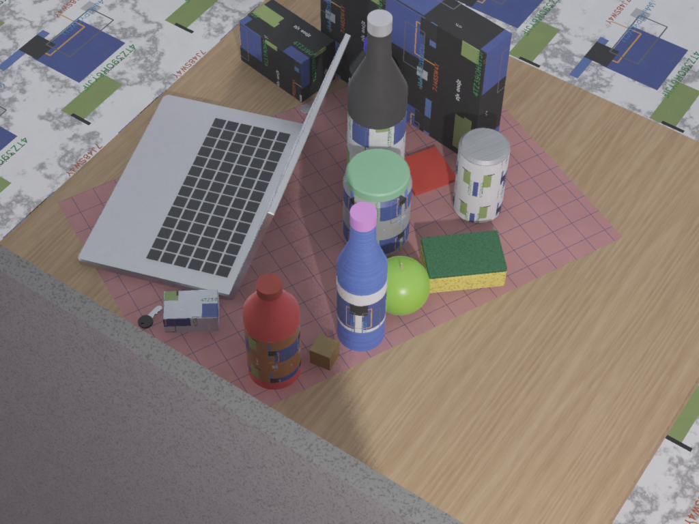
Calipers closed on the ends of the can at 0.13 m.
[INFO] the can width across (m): 0.06
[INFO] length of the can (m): 0.13
